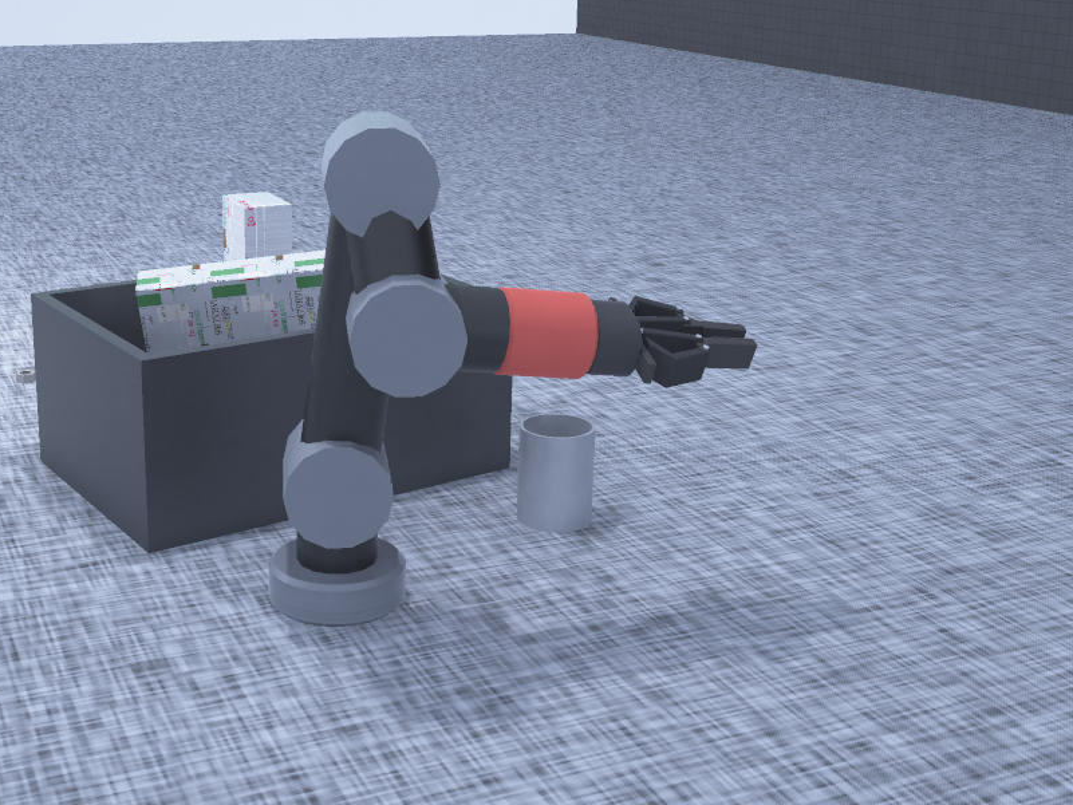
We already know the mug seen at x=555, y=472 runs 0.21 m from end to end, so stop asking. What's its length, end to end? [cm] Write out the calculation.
Physical size ≈ 21.0 cm, as given
So the length is 21.0 cm.
